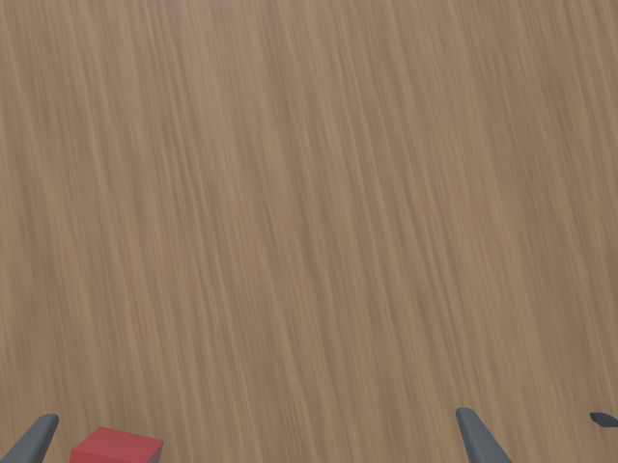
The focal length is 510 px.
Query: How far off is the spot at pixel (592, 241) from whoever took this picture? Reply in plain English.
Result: It's 25.6 centimeters away.
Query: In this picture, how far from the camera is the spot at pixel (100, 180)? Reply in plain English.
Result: It's roughly 25.3 centimeters from the lens.
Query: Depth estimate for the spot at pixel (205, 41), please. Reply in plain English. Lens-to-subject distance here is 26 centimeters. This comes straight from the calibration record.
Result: The depth is 26 centimeters.
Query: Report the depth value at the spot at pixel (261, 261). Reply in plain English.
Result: 25.1 centimeters from the camera.
